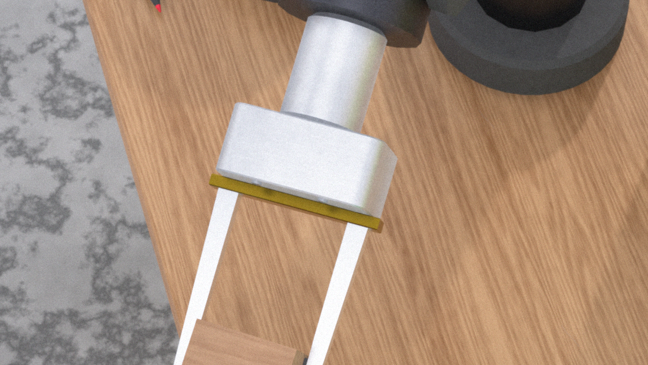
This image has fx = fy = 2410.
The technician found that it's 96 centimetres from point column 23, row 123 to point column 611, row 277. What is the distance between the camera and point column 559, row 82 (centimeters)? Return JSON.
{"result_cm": 149.9}
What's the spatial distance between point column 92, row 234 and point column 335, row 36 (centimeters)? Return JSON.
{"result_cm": 106.7}
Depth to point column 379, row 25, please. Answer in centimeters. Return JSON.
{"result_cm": 117.6}
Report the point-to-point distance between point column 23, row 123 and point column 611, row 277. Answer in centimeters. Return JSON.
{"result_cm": 96}
